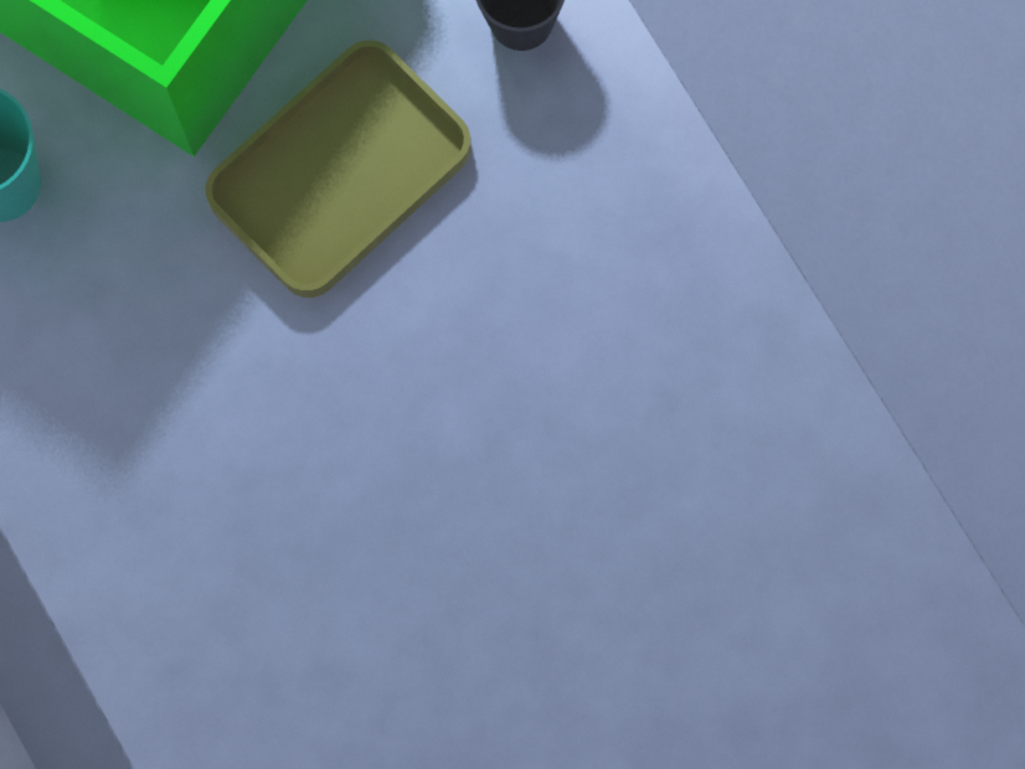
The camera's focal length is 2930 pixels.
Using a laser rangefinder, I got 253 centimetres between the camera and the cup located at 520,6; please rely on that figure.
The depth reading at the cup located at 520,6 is 253 centimetres.
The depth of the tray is 250 centimetres.
